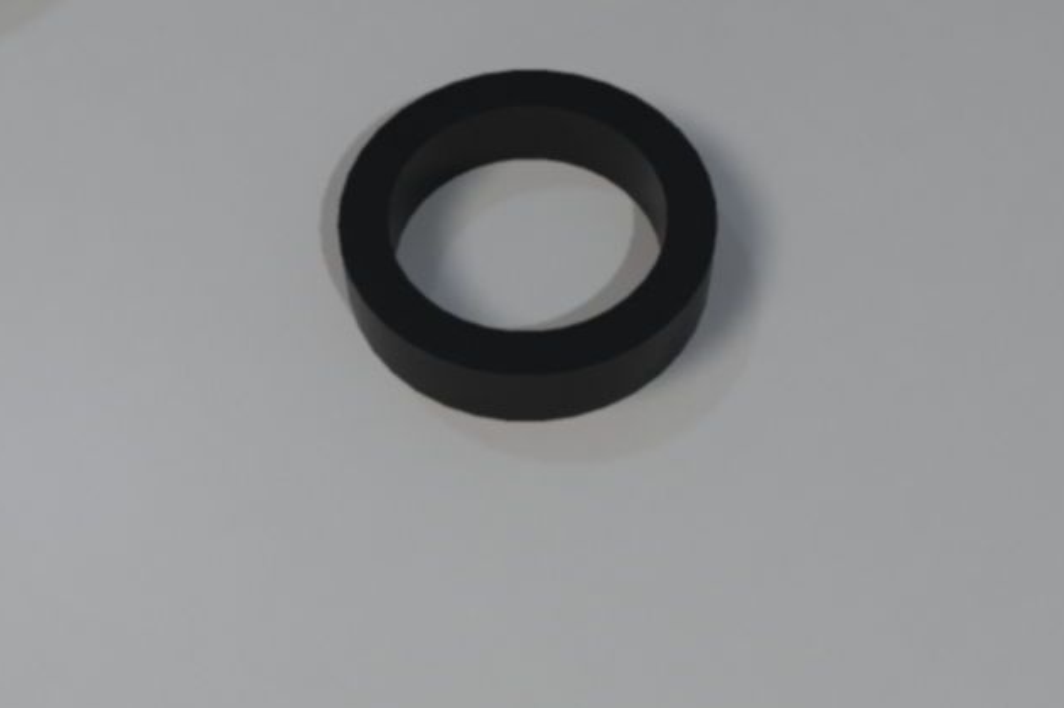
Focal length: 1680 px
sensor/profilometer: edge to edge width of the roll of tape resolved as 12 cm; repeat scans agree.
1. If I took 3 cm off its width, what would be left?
9 cm.
